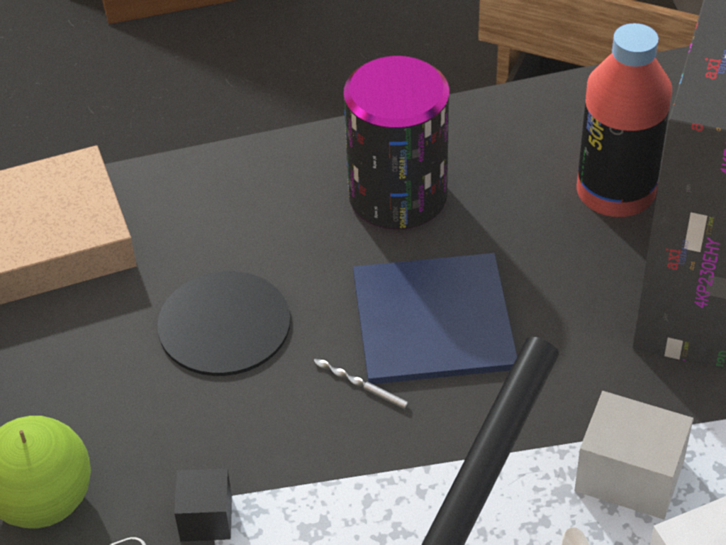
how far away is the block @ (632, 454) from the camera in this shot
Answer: 38.2 inches.
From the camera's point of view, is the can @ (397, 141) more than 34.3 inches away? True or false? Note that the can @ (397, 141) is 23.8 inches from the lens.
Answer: False.
